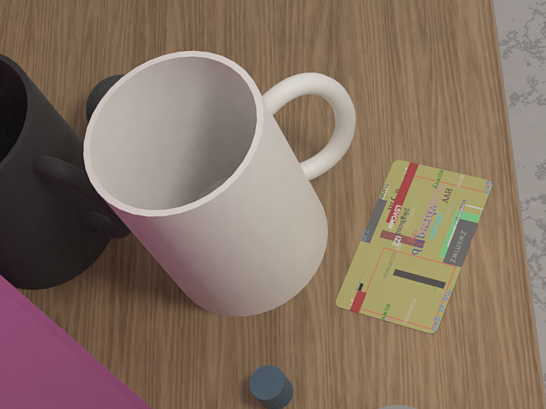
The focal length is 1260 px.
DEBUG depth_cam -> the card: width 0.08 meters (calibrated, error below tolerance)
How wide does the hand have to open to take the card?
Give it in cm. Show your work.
Actual size ≈ 8.0 cm (from the question)
Answer: 8.0 cm
